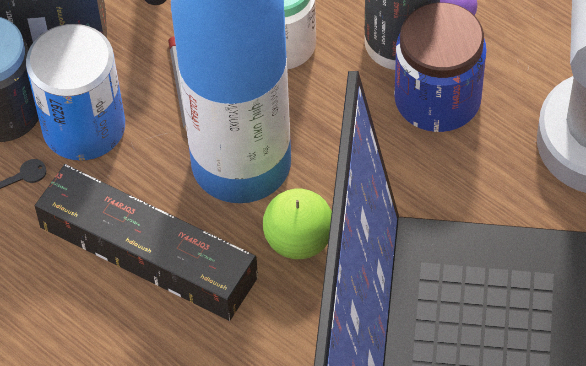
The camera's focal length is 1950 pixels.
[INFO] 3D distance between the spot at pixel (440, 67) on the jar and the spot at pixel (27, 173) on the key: 0.4 m.
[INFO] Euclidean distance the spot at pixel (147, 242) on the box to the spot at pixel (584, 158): 0.4 m.
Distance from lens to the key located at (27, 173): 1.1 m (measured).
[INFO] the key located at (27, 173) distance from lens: 1.1 m.
